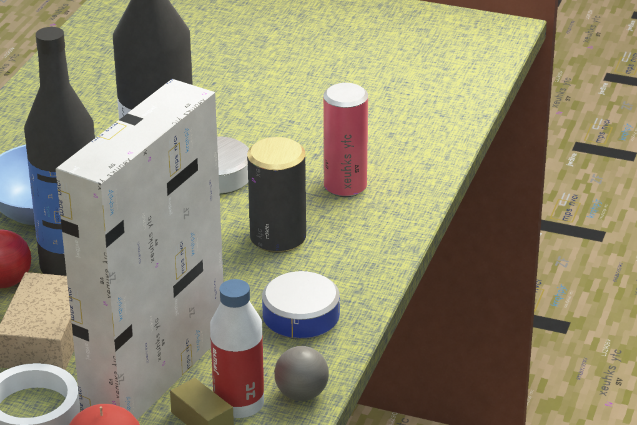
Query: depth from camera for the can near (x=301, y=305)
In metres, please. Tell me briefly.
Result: Along the camera's viewing axis, the can near (x=301, y=305) is 1.98 m out.
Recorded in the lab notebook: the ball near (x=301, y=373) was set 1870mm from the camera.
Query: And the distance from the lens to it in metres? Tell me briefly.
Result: The depth of the ball near (x=301, y=373) is 1.87 m.
